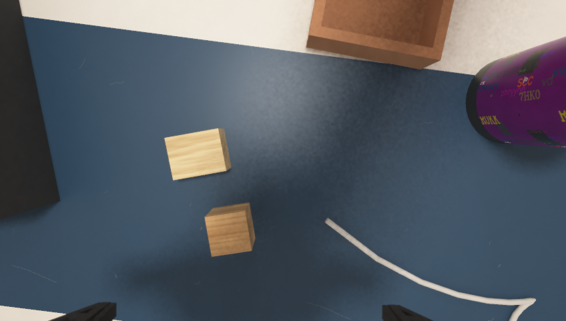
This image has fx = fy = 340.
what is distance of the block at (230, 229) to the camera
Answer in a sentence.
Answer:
The block at (230, 229) sits 249 millimetres from the camera.
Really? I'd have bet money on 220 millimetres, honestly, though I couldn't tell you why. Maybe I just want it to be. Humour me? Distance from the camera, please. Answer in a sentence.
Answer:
The block at (230, 229) sits 249 millimetres from the camera.
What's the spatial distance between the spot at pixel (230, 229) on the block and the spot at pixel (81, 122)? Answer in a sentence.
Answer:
The Euclidean distance from the spot at pixel (230, 229) on the block to the spot at pixel (81, 122) measures 150 millimetres.
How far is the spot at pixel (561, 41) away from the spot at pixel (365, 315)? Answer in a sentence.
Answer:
A straight line from the spot at pixel (561, 41) to the spot at pixel (365, 315) would be 236 millimetres long.
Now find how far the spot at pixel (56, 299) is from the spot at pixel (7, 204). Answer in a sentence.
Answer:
The 3D distance between the spot at pixel (7, 204) and the spot at pixel (56, 299) comes to 106 millimetres.
